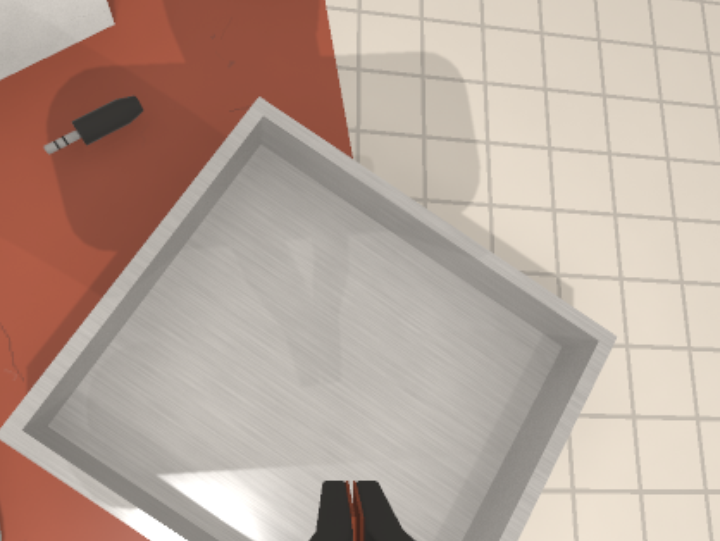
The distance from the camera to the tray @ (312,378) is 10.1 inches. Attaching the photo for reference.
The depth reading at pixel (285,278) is 10.5 inches.
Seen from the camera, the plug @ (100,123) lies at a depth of 10 inches.
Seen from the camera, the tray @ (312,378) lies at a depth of 10.1 inches.
